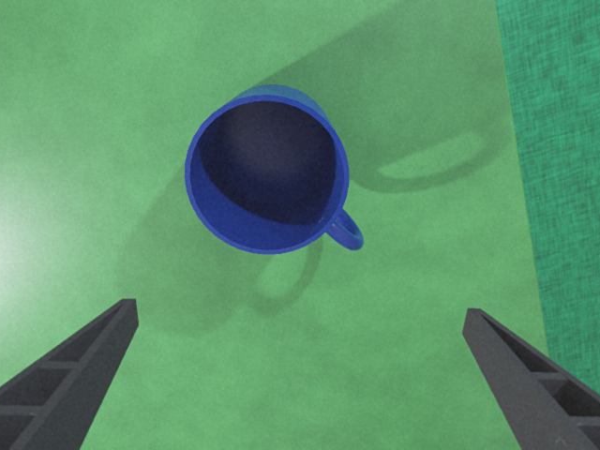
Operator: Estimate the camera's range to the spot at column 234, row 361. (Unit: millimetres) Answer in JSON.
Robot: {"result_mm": 387}
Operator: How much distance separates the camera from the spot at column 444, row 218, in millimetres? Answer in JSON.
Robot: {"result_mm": 340}
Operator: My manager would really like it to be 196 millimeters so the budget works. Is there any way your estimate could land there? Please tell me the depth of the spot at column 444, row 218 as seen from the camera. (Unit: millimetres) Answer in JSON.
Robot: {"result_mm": 340}
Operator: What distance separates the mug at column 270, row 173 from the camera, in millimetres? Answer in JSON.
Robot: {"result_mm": 319}
